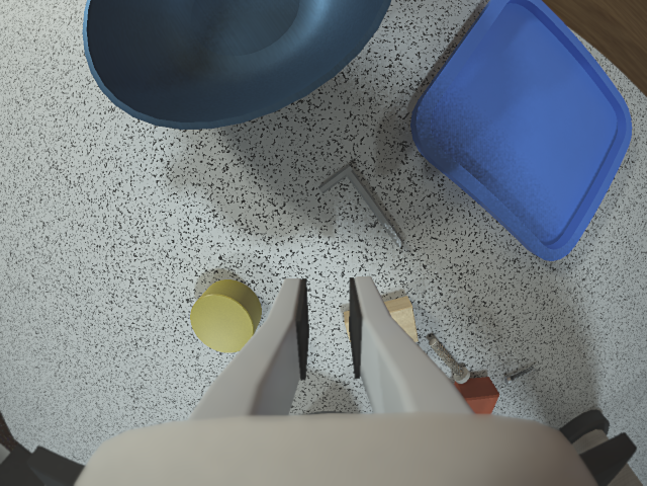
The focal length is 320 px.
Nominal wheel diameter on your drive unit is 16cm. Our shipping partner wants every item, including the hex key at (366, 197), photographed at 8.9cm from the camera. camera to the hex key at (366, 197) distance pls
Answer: 16.4cm
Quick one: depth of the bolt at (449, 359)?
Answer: 18.5cm
